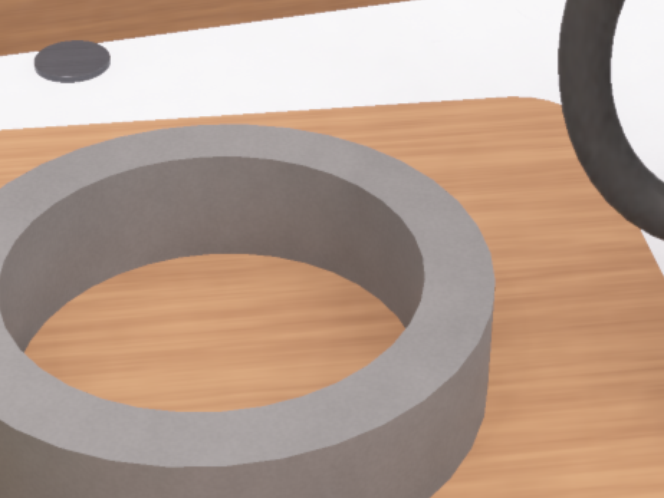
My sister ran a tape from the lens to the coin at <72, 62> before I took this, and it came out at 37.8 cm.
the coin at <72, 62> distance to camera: 37.8 cm.
